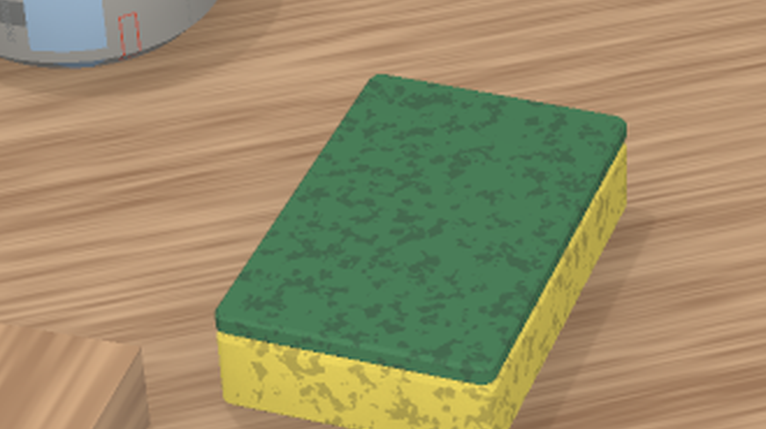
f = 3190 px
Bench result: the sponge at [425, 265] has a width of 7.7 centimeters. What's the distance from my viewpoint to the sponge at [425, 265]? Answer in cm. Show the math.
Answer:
True size = 7.7 cm (from the question)
Endpoints: (295, 192), (558, 330)
Size in pixels = √((558 − 295)² + (330 − 192)²) = 297 px
Distance from the camera = focal length × true size ÷ size in pixels = 3190 × 7.7 ÷ 297 = 82.7 cm
